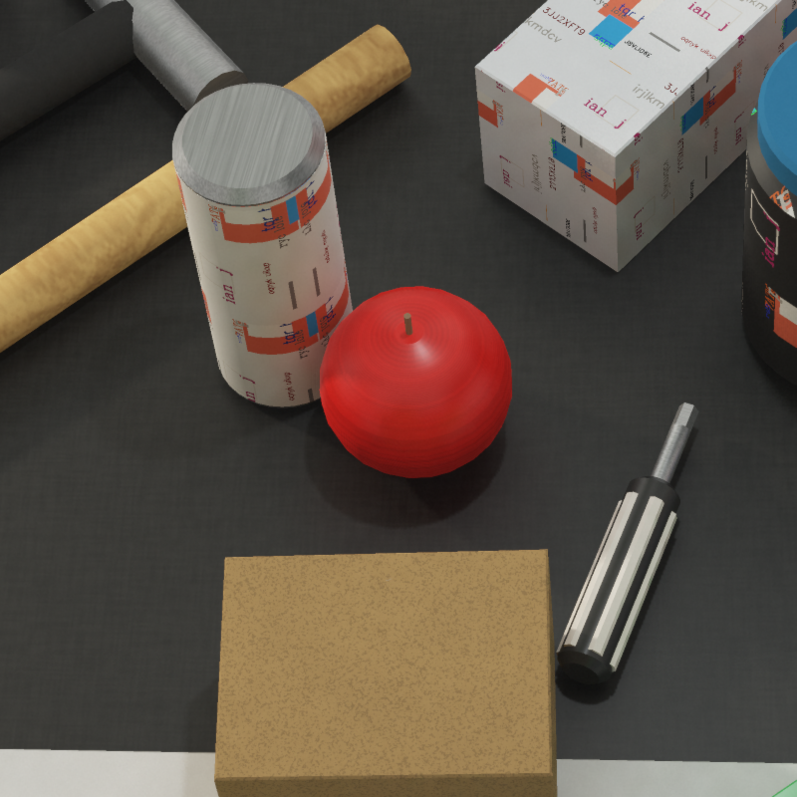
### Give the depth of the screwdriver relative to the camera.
105.7 centimetres

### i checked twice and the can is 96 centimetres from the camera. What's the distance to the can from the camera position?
96 centimetres

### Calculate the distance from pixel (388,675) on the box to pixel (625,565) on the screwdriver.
10.3 centimetres

